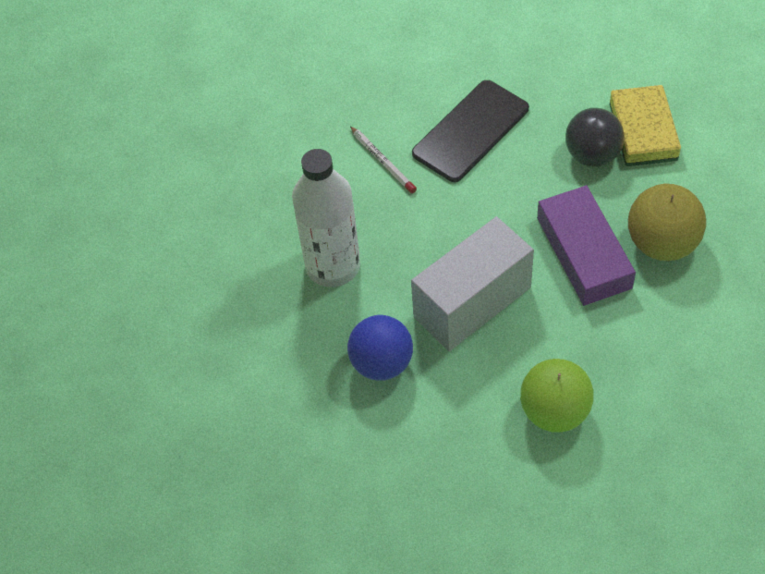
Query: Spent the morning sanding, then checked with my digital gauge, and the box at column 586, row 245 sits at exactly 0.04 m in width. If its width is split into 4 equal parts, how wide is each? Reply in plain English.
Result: That comes to 0.01 m.
